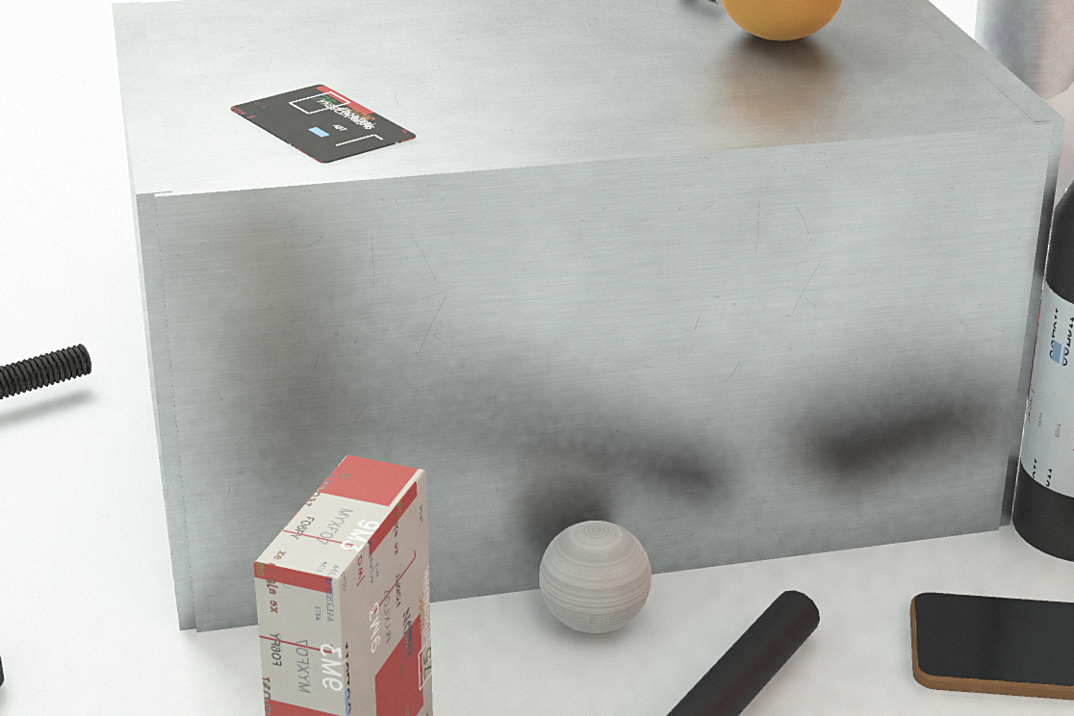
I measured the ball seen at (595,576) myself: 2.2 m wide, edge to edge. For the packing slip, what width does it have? That 2.2 m doesn't fit this picture. I'd estimate 2.2 inches.
